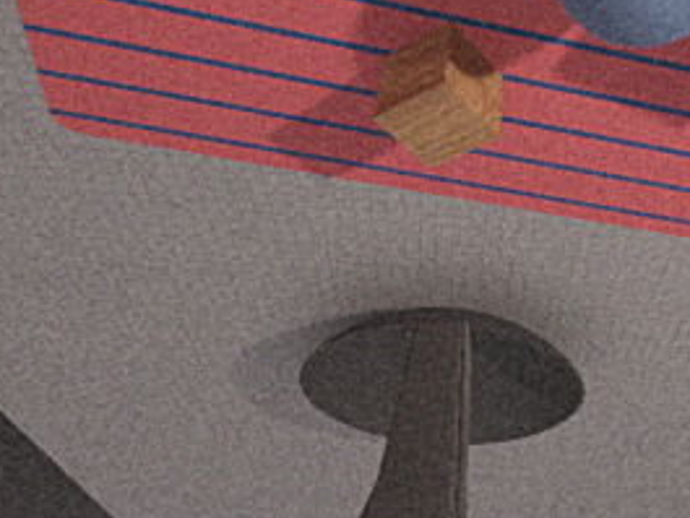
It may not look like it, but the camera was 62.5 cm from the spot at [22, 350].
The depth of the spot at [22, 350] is 62.5 cm.
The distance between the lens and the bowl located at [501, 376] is 55.8 cm.
